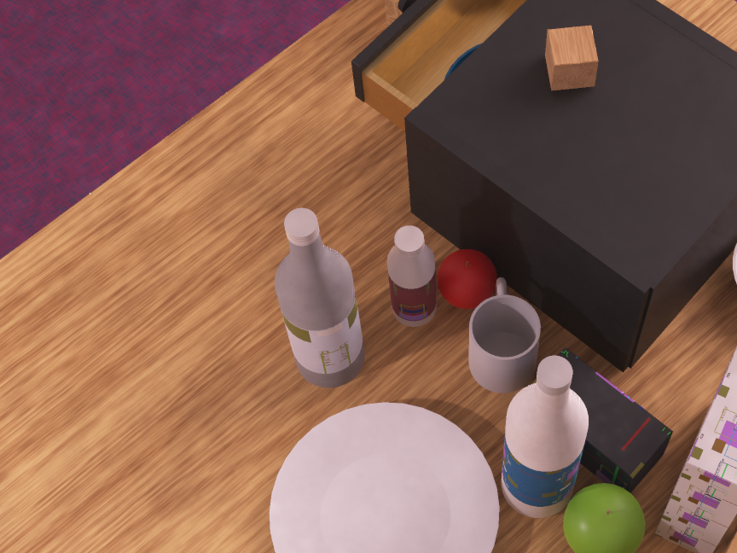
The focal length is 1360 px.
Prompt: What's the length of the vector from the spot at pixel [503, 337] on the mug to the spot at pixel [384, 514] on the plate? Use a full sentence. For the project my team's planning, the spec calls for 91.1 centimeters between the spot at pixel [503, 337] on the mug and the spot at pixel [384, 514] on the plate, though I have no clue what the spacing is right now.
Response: A string stretched from the spot at pixel [503, 337] on the mug to the spot at pixel [384, 514] on the plate would measure 23.6 centimeters.

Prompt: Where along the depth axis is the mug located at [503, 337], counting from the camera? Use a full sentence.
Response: The z-distance from the camera to the mug located at [503, 337] is 148.5 centimeters.

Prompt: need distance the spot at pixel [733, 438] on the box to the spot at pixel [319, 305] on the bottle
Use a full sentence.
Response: Going straight from the spot at pixel [733, 438] on the box to the spot at pixel [319, 305] on the bottle covers 40.3 centimeters.

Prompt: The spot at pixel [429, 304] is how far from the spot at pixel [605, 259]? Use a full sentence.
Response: A straight line from the spot at pixel [605, 259] to the spot at pixel [429, 304] would be 23.4 centimeters long.

